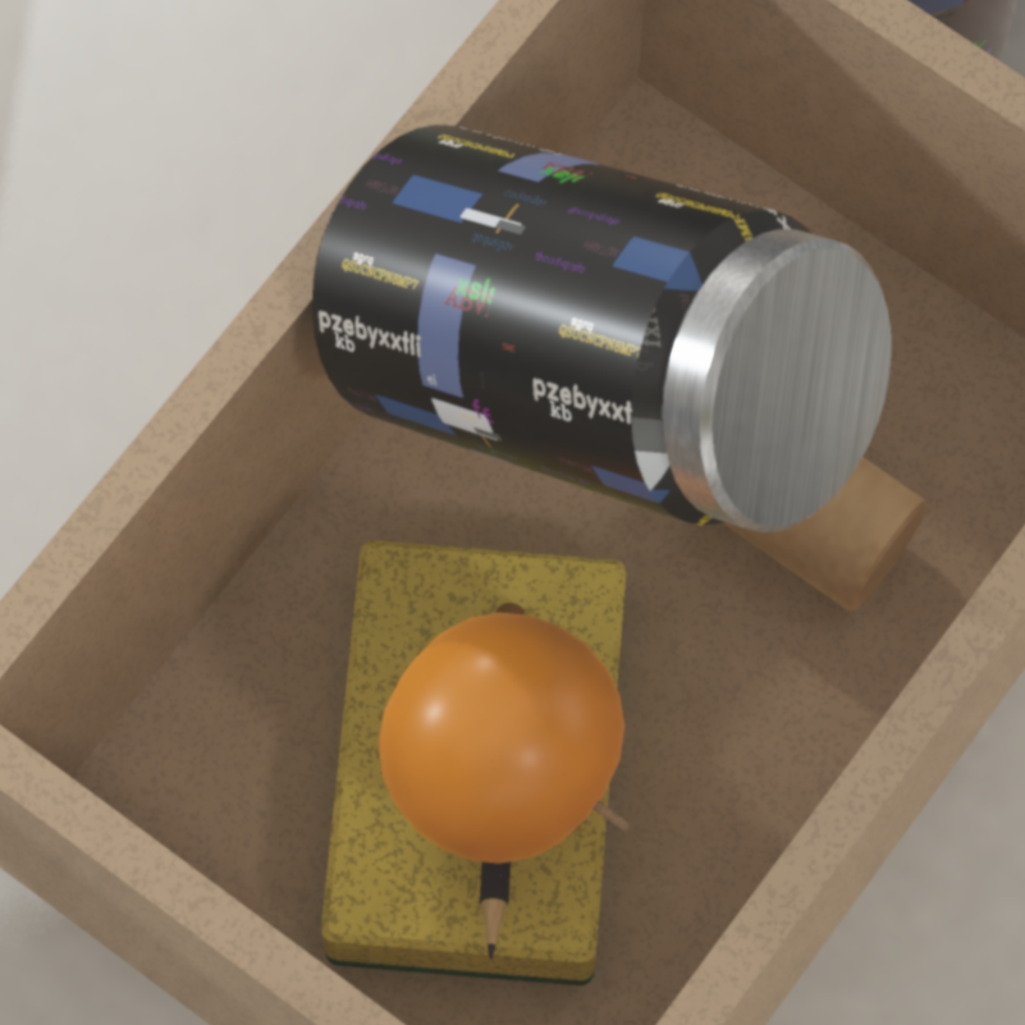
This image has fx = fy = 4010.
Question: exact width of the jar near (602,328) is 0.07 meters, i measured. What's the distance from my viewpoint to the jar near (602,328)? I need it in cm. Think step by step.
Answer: Actual size ≈ 7.0 cm (your figure)
Endpoints: (550, 477), (650, 178)
Size in the image = √((650 - 550)² + (477 - 178)²) = 315 px
Depth = focal length × actual size / size in the image = 4010 × 7.0 / 315 = 89.1 cm
